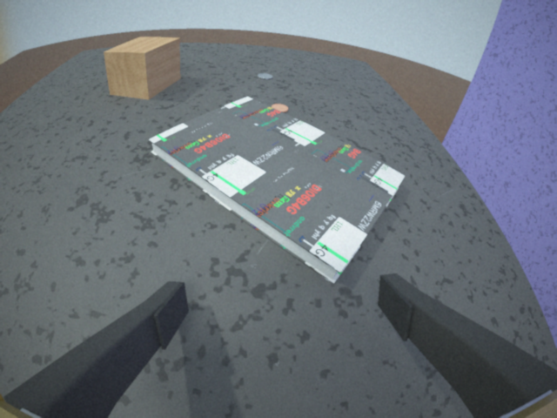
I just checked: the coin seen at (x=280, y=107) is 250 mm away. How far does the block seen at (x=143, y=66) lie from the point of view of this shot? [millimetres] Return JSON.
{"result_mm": 216}

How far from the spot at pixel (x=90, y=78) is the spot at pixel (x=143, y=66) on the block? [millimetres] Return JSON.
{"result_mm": 132}

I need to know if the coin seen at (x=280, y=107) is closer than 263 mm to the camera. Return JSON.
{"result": true}

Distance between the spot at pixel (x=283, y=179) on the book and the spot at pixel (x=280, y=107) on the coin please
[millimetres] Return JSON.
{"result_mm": 115}

